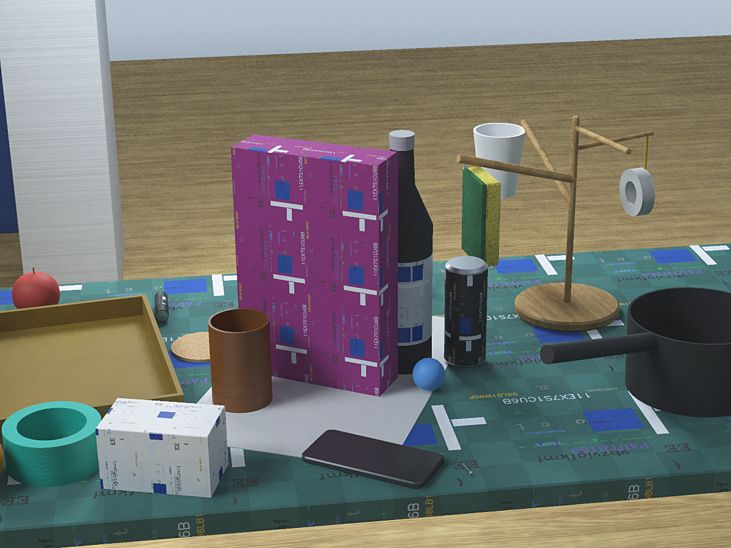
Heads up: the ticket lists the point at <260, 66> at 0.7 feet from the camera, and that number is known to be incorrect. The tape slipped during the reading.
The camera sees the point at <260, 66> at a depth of 19.6 feet.
